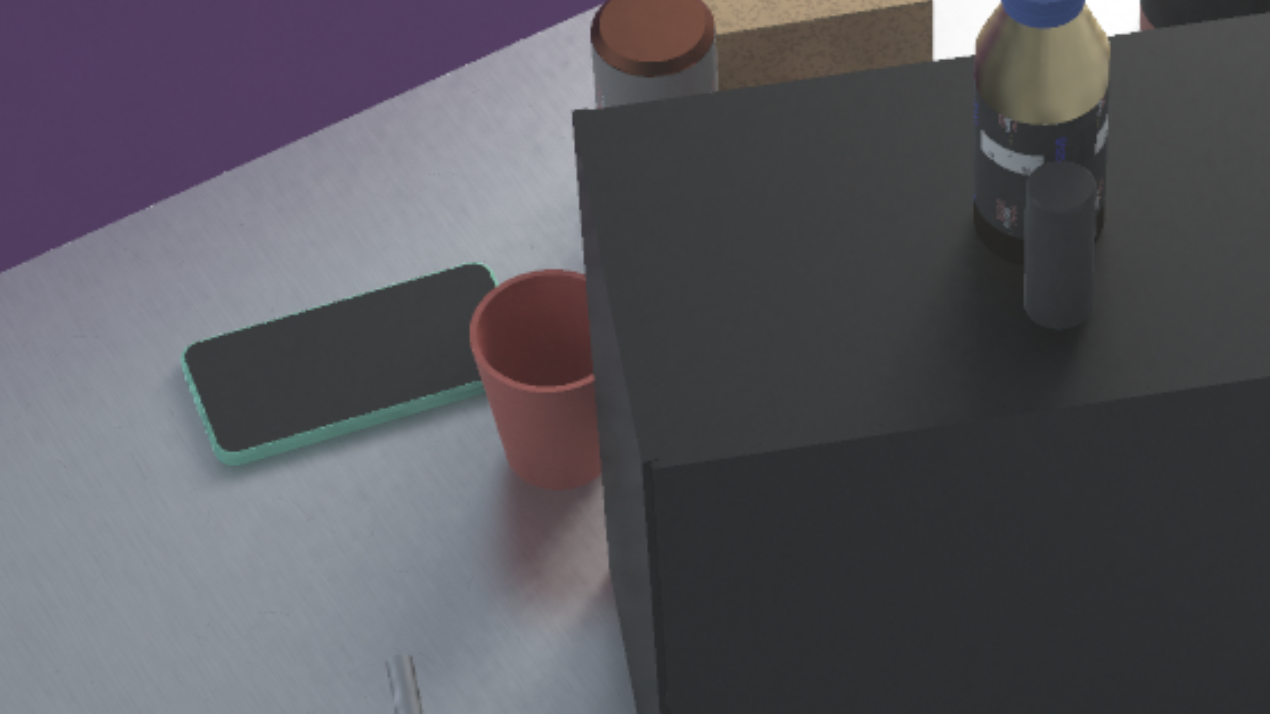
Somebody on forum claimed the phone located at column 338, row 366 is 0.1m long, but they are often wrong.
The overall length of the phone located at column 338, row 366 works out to 0.12m.
